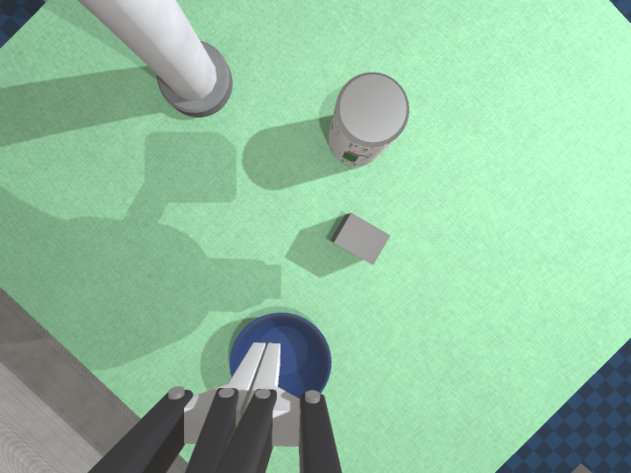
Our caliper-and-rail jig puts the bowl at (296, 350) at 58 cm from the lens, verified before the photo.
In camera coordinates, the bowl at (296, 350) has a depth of 58 cm.
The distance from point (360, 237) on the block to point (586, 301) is 46 cm.
